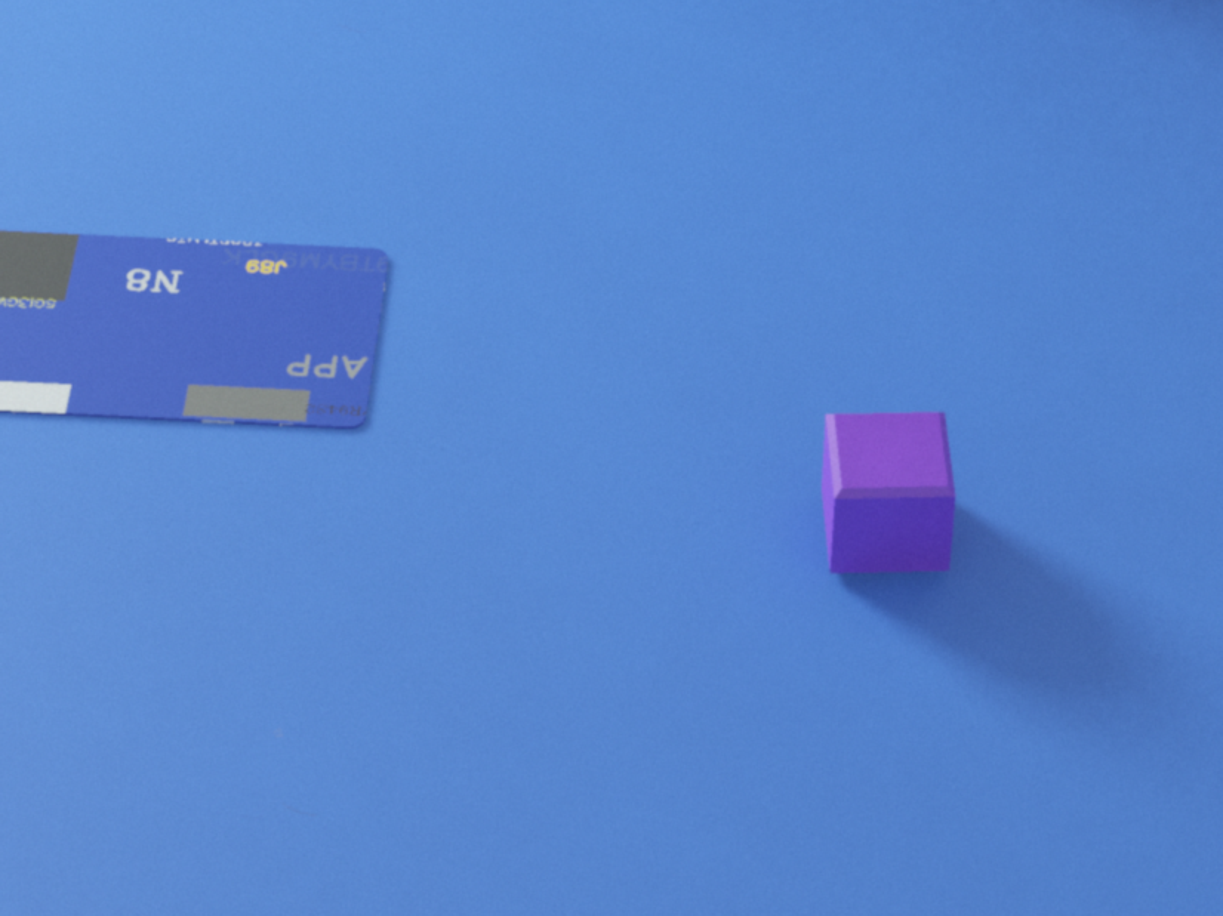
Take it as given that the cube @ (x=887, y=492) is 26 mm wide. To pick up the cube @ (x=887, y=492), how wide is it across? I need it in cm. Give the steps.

True size = 2.6 cm, as given
There's nothing to calculate: the width is 2.6 cm.
